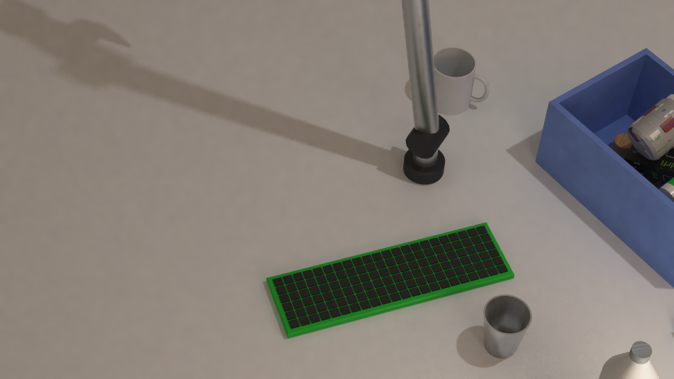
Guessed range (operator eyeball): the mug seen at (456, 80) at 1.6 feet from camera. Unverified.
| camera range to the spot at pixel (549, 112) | 7.8 feet |
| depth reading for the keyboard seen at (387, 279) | 7.4 feet |
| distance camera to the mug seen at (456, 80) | 8.1 feet |
